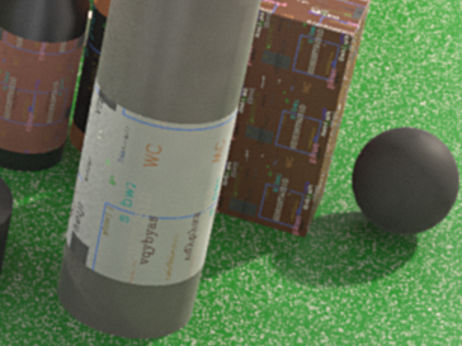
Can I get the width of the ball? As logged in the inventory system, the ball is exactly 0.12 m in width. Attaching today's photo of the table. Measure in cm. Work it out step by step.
Real size = 12.0 cm, as given
Answer: 12.0 cm
